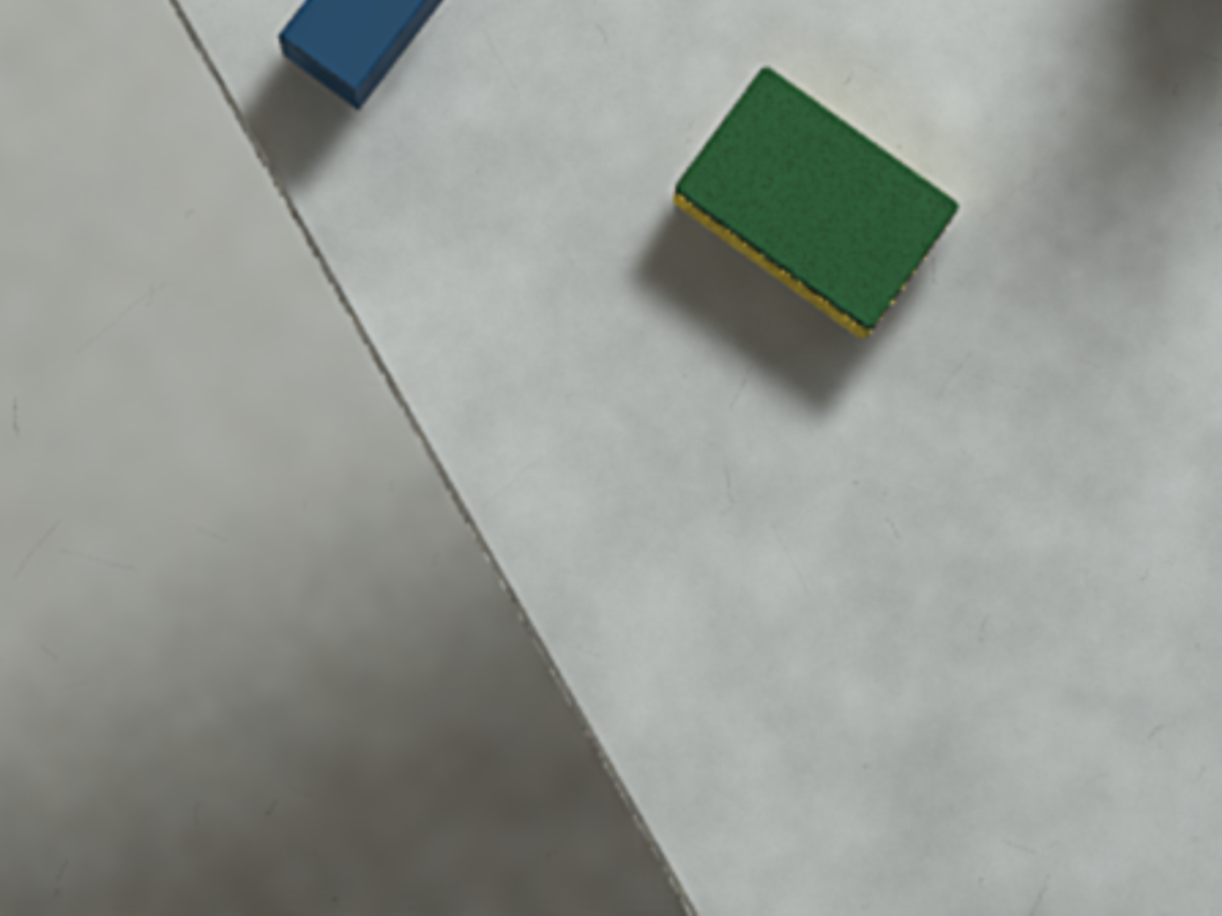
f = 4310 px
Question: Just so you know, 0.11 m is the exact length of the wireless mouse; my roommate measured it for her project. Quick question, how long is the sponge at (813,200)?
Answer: 0.09 m

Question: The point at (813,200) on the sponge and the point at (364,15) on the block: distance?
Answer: 0.18 m

